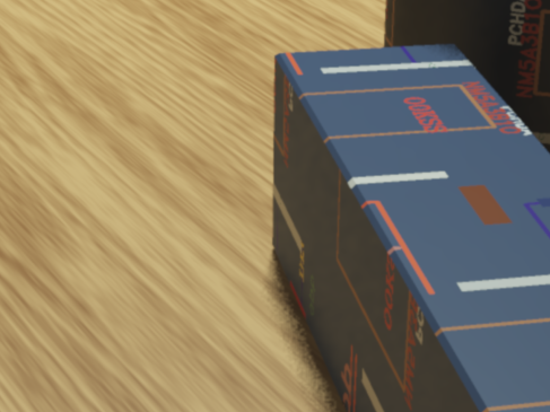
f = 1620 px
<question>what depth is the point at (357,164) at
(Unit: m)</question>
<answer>about 0.27 meters</answer>
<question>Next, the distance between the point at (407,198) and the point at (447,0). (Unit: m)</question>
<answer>about 0.092 meters</answer>
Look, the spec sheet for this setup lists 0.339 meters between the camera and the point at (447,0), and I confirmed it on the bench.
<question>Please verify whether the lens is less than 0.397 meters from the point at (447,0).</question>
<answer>yes</answer>
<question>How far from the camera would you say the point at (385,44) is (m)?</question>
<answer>about 0.368 meters</answer>
